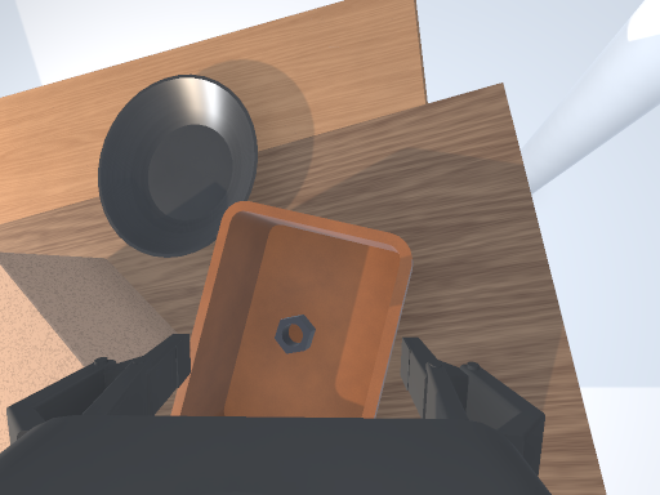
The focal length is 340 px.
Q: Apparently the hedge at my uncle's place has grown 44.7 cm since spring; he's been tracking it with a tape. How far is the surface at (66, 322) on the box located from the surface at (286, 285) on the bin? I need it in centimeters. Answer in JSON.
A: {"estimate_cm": 15}
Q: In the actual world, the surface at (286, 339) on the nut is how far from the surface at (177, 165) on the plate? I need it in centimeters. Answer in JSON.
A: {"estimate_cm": 18.5}
